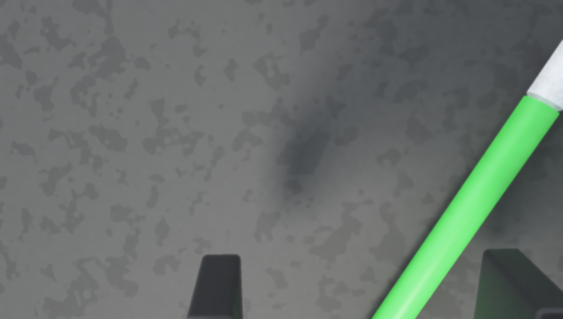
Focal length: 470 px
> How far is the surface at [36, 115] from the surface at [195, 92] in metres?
0.048
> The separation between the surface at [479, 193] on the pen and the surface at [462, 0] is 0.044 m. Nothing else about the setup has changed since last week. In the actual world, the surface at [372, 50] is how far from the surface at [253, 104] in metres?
0.032
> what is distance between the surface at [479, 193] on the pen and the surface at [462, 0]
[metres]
0.044
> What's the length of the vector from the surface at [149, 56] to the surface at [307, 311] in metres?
0.079
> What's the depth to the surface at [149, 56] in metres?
0.124
